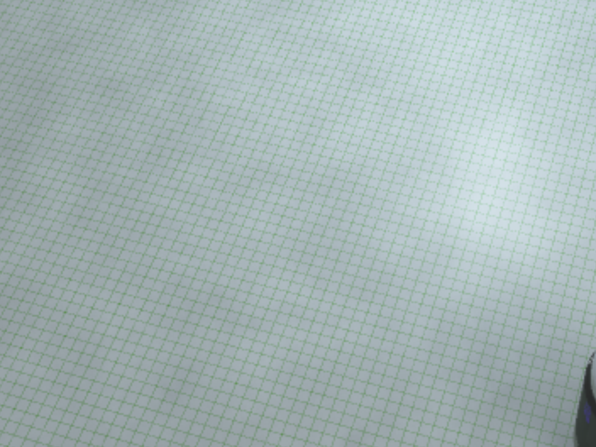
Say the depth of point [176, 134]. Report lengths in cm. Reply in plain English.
Estimated at 94.8 cm.
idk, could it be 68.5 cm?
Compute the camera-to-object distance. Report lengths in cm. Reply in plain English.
About 94.8 cm from the camera.
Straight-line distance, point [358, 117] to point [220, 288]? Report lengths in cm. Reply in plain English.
It's about 17.4 cm.
